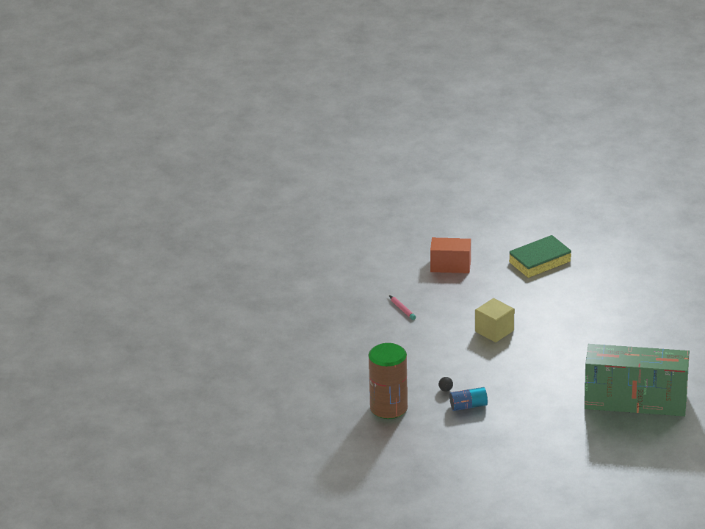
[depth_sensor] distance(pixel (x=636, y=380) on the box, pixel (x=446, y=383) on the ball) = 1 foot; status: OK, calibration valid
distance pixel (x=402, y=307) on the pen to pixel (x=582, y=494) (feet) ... 2
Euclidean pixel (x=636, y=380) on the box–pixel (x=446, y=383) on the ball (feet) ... 1
